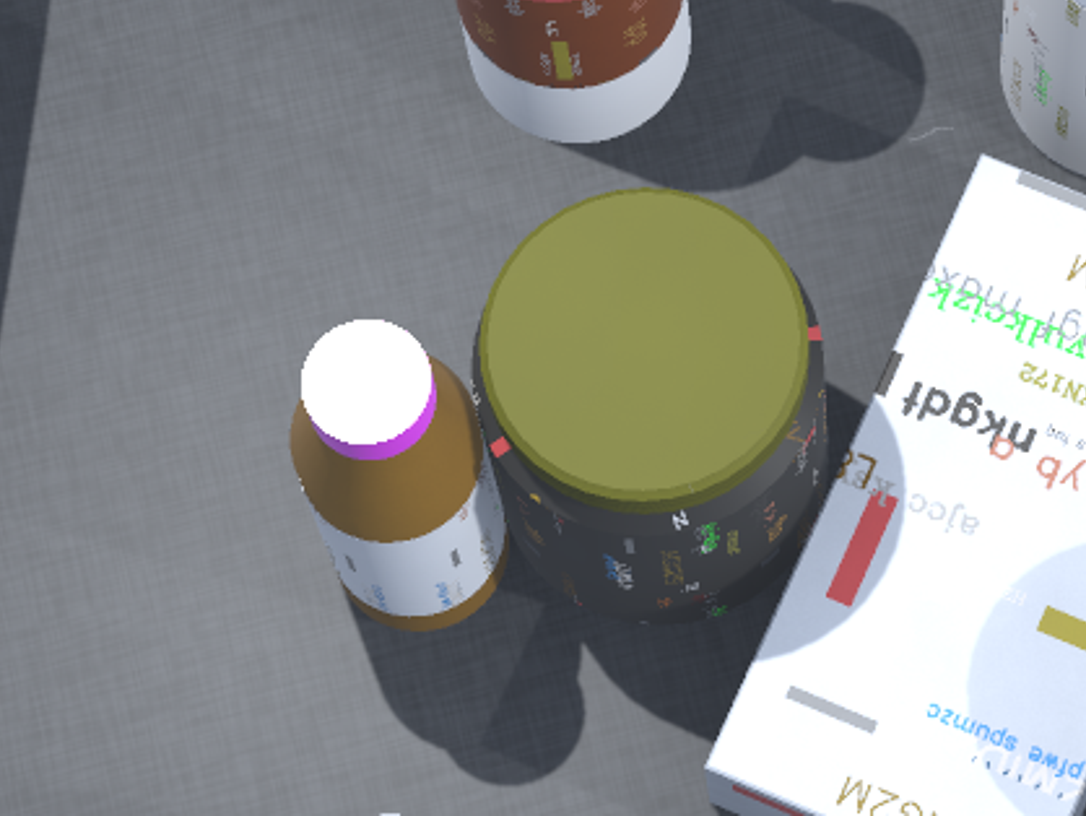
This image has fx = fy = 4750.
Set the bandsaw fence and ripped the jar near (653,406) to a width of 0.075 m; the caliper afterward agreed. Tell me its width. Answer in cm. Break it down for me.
Physical size = 7.5 cm (as stated)
So the width is 7.5 cm.
